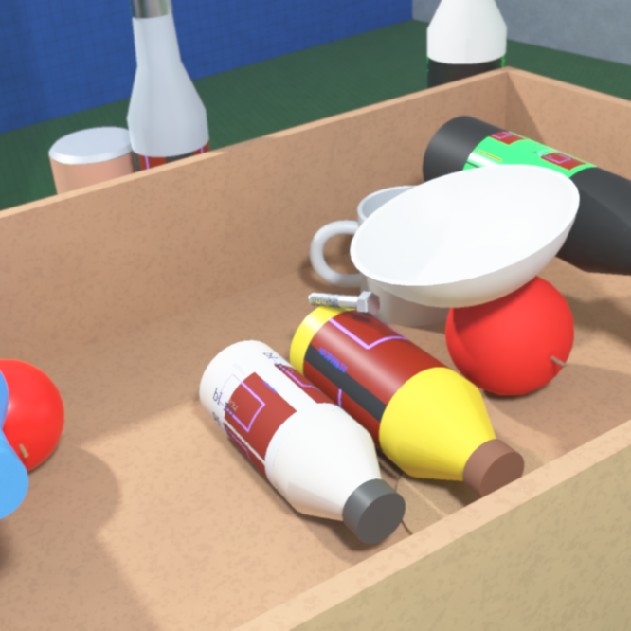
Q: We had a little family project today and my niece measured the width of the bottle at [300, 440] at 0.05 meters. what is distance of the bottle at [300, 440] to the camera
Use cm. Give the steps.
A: Real span: about 5.0 cm (from the question)
Endpoints: (269, 479), (340, 408)
Apparent span = sqrt((340 - 269)^2 + (479 - 408)^2) = 100 px
Focal length: about 920 px
Depth = focal length * real span / apparent span = 920 * 5.0 / 100 = 46.0 cm
